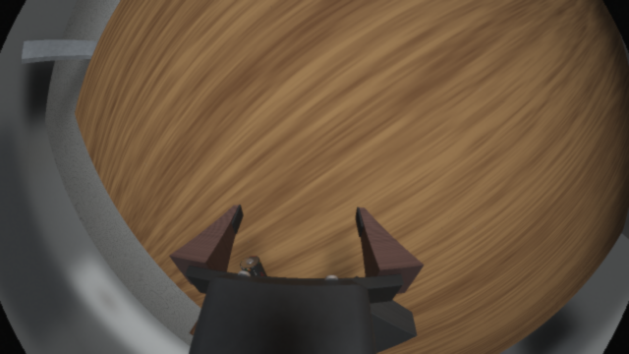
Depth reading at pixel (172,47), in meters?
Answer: 0.139
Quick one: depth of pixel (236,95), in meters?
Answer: 0.148
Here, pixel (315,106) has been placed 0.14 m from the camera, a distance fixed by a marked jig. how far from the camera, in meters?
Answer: 0.14
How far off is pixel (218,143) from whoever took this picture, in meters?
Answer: 0.159
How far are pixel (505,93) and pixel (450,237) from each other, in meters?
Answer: 0.134
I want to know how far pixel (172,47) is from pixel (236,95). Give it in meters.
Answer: 0.091
